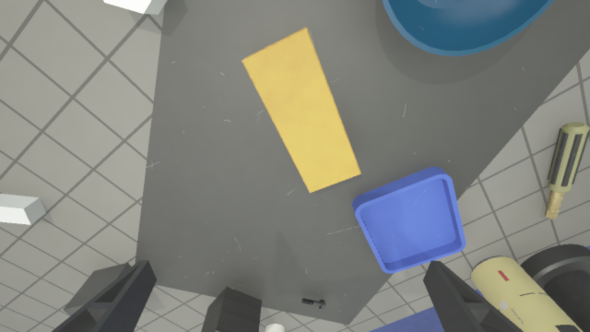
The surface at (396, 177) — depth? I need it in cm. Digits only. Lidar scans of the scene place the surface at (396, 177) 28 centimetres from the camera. 28
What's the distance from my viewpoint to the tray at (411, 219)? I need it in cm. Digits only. 30.7
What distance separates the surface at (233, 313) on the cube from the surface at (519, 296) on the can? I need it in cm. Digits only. 35.8
